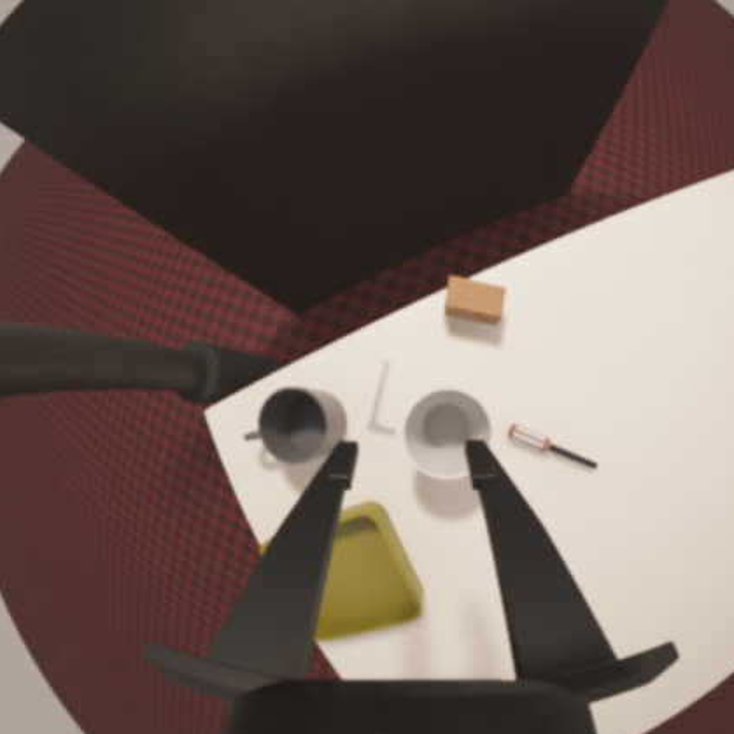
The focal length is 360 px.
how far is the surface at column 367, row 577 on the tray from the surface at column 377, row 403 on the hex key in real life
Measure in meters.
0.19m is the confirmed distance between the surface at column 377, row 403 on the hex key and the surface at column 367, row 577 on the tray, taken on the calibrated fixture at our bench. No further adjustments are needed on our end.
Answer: 0.19m.
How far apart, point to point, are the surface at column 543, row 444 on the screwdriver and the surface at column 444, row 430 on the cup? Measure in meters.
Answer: 0.099m.
